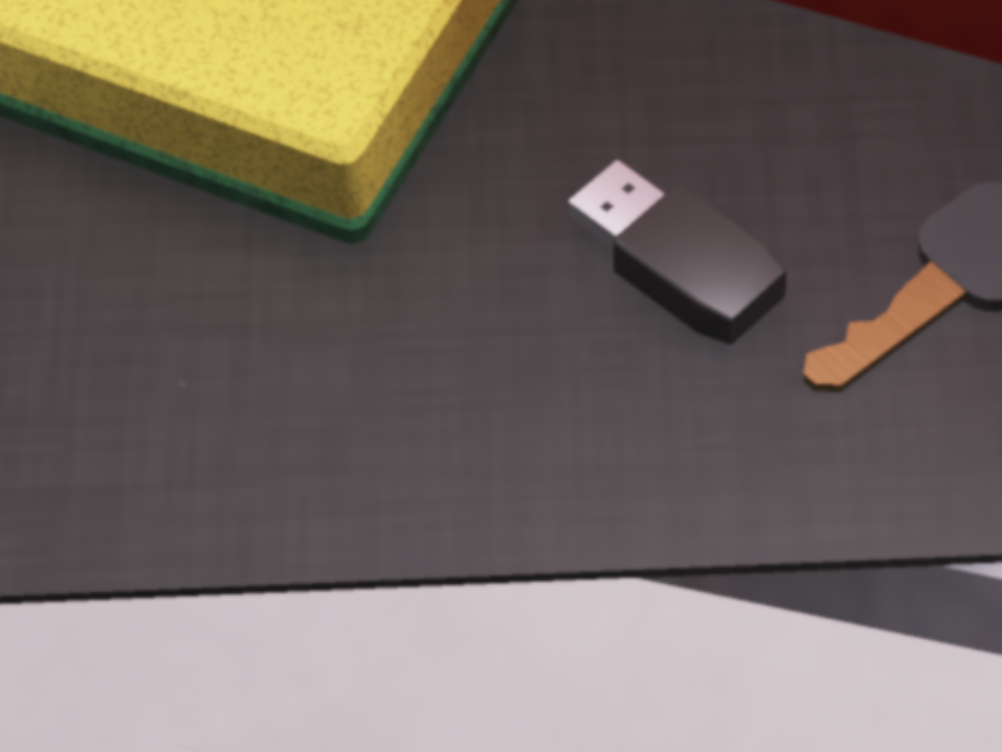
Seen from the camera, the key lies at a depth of 575 millimetres.
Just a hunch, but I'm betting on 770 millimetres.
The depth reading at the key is 575 millimetres.
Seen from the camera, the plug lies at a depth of 569 millimetres.
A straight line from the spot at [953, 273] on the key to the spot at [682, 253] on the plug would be 45 millimetres long.
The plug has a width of 18 millimetres.
